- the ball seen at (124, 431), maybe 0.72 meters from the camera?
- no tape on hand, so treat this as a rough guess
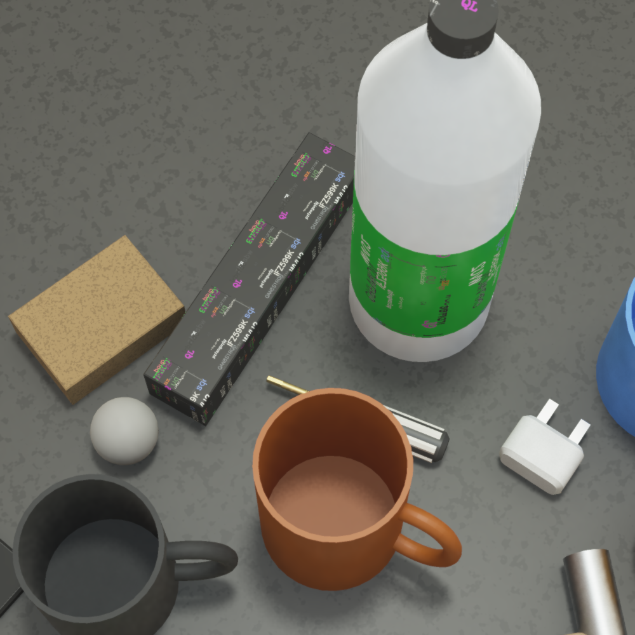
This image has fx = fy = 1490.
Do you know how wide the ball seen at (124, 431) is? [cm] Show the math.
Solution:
Depth: about 86.5 cm
Endpoints: (93, 415), (154, 446)
Apparent size = sqrt((154 - 93)^2 + (446 - 415)^2) = 68 px
Physical size = depth * apparent size / focal length = 86.5 * 68 / 1490 = 3.9 cm
